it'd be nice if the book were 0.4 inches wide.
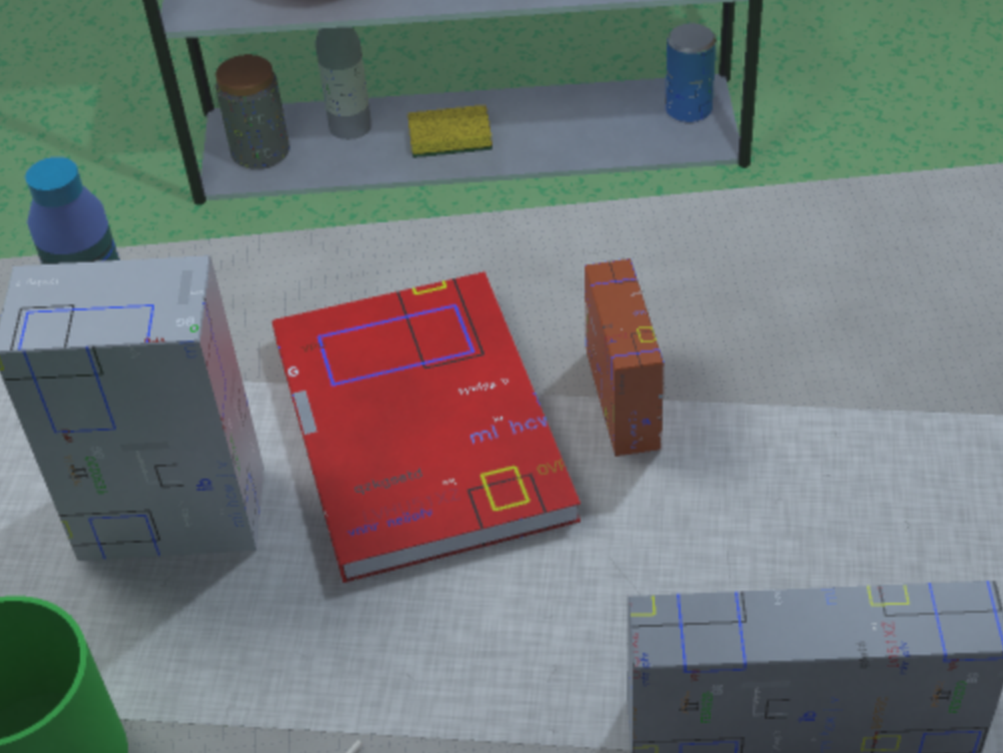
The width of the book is 5.3 inches.
